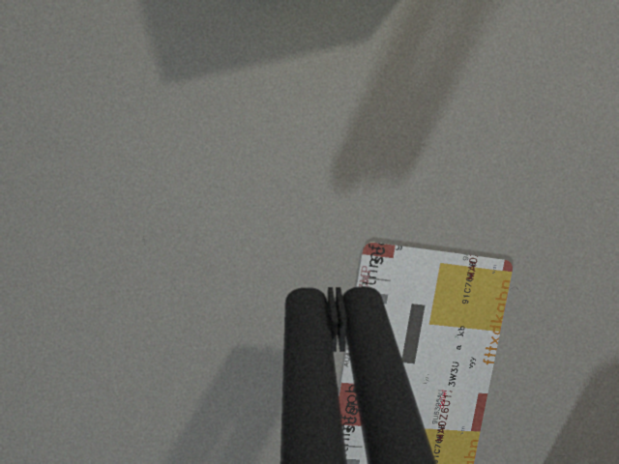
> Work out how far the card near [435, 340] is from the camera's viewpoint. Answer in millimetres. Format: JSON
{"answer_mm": 136}
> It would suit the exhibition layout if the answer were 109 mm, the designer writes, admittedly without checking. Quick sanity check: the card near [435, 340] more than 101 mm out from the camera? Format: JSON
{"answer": true}
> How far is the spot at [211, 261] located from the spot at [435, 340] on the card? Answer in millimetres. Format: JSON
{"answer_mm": 80}
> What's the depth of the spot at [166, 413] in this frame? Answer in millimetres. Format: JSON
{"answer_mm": 127}
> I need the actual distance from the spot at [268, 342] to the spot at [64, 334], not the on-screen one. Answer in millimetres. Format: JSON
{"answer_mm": 62}
